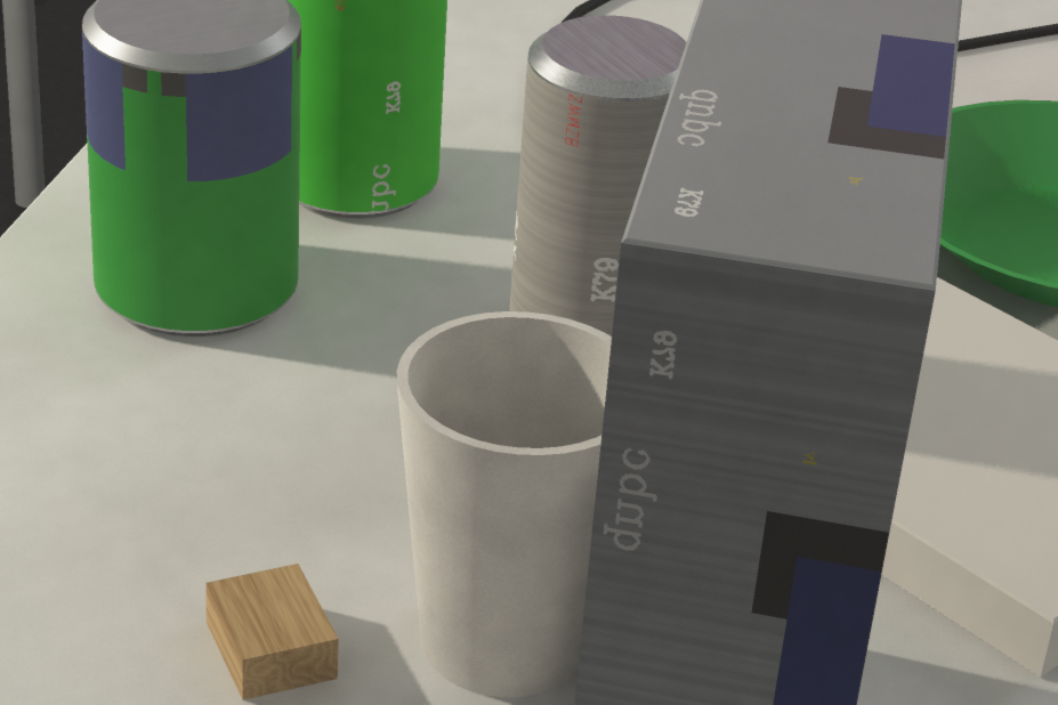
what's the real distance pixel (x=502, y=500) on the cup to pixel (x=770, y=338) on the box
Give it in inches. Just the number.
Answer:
6.3
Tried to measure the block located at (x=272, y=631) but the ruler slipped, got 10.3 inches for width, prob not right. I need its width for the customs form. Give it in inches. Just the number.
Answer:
1.3
